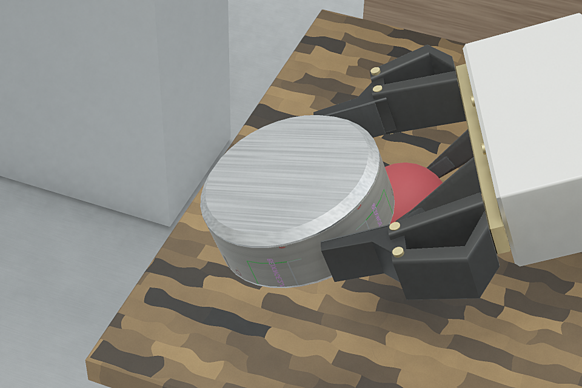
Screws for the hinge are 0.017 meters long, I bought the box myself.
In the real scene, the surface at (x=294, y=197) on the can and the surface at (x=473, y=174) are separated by 0.3 meters, point to point.
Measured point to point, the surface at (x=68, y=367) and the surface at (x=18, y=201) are 0.38 meters apart.
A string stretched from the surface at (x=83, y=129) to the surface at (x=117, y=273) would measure 0.24 meters.
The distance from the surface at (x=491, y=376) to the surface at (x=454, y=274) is 0.49 meters.
